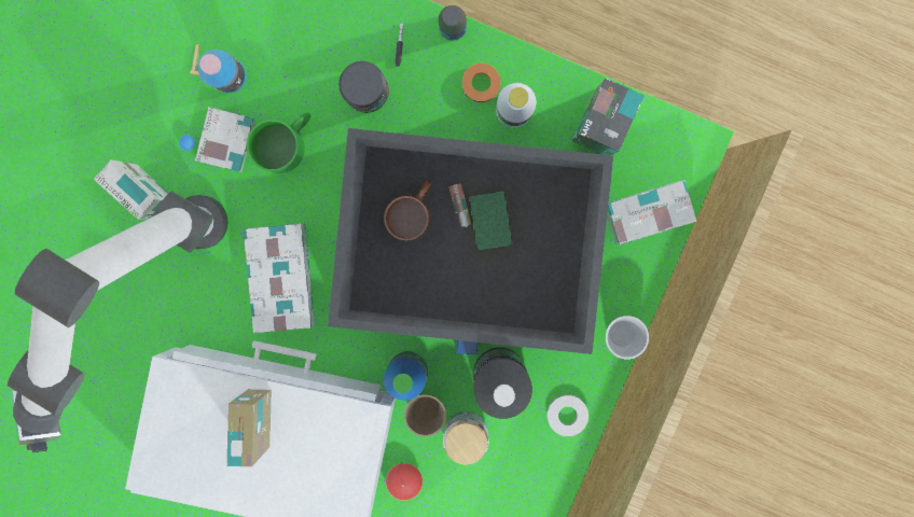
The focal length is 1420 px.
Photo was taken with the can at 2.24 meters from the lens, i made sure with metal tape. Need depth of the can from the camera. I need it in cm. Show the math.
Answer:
Depth = 224.0 cm (from the question)
So the depth is 224.0 cm.
